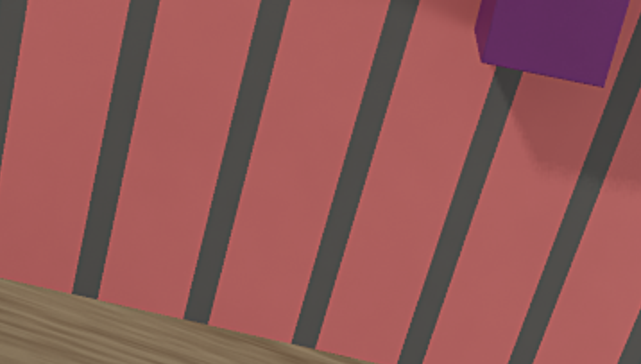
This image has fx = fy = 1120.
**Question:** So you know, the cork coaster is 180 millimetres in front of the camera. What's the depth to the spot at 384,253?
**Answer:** Roughly 368 millimetres

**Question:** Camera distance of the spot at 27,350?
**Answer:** Roughly 391 millimetres

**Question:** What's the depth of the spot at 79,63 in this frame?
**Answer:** Roughly 346 millimetres

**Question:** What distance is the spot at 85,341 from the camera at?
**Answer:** Roughly 389 millimetres

